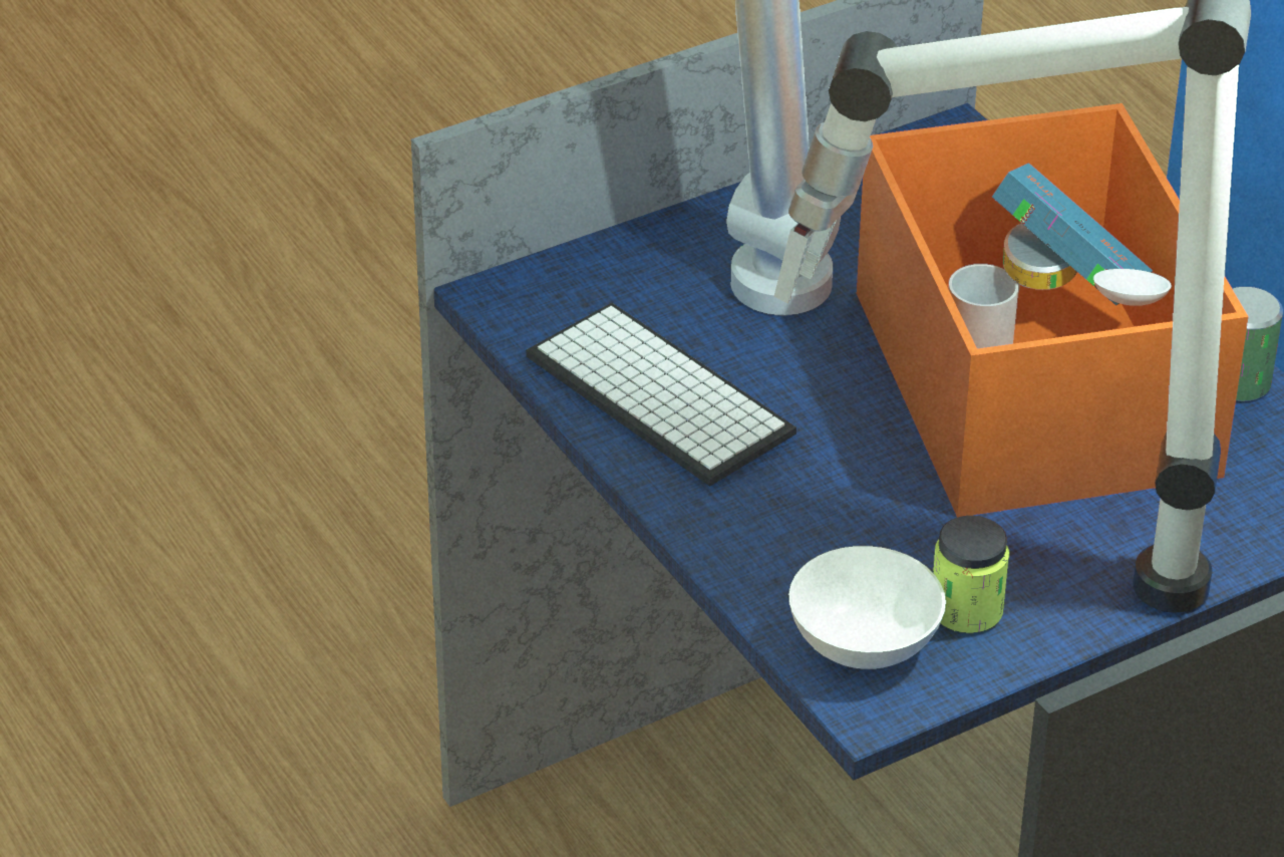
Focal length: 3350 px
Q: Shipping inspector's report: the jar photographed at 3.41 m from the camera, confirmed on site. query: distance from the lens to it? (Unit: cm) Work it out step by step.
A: Depth = 341.0 cm, as given
No estimate is needed, so the answer is 341.0 cm.
